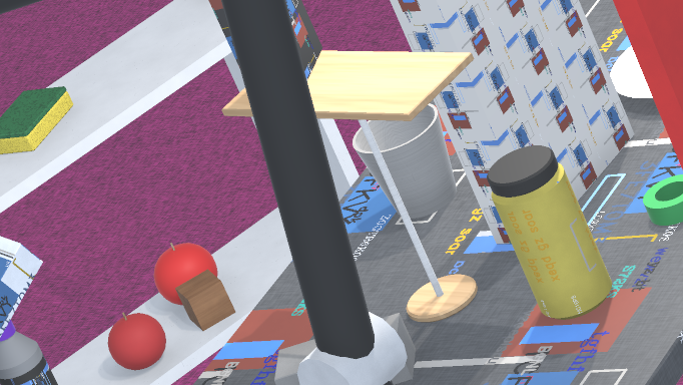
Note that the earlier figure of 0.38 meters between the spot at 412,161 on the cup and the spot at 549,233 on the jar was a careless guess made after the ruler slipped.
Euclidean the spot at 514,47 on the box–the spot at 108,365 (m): 1.46
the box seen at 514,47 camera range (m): 4.07
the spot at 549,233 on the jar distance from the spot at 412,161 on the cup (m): 0.32
